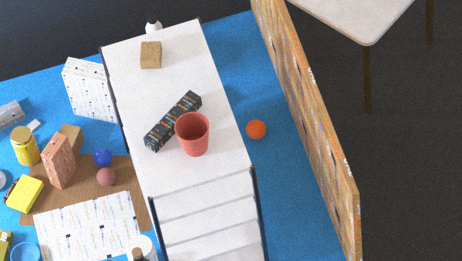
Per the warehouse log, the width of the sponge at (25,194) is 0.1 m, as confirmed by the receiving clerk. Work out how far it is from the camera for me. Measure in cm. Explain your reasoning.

Physical size = 10.0 cm (as stated)
Opposite edges: (14, 188), (35, 200)
Size in pixels = sqrt((35 - 14)^2 + (200 - 188)^2) = 24 px
Focal length: about 1640 px
Distance = focal length * physical size / size in pixels = 1640 * 10.0 / 24 = 683.3 cm
